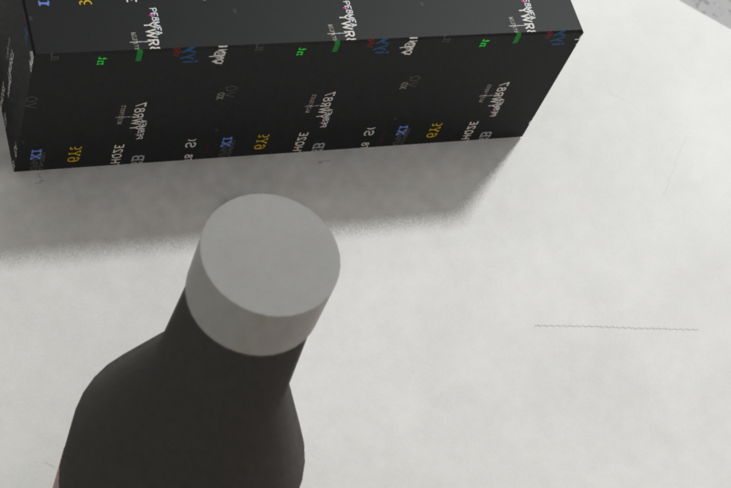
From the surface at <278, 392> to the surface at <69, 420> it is 21 cm.
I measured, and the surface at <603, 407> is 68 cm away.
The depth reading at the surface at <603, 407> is 68 cm.
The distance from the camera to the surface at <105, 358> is 63 cm.
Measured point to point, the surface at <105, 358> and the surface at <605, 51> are 29 cm apart.
